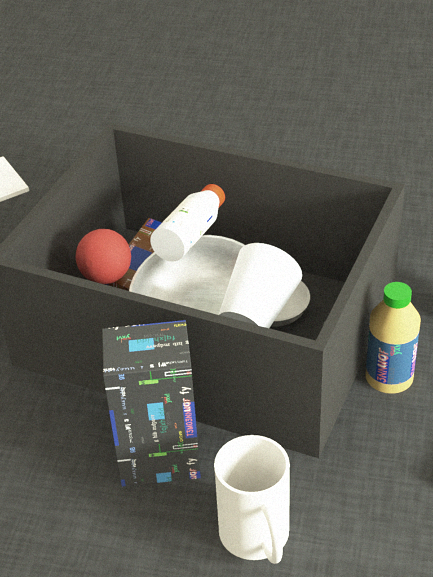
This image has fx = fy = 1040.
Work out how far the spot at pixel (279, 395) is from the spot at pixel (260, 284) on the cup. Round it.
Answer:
12cm
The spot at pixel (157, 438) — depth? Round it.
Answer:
109cm
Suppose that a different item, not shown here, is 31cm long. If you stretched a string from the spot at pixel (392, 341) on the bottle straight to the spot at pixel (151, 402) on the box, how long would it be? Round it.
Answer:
29cm
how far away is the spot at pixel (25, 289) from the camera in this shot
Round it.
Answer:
118cm
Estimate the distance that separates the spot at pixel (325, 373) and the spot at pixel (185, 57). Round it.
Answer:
92cm
